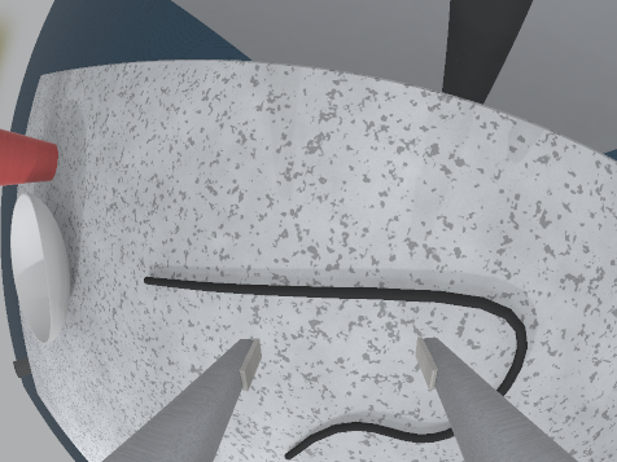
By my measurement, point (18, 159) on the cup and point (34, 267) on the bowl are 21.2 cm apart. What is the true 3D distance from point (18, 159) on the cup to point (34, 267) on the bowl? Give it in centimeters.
According to the information above, 21.2 cm.
